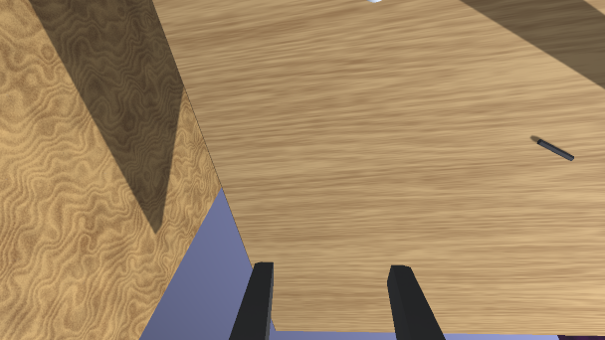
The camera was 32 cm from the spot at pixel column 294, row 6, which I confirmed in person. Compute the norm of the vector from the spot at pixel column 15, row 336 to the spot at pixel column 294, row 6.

48.5 cm

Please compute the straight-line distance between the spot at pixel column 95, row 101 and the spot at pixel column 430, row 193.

51.8 cm

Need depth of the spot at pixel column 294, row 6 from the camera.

32 cm

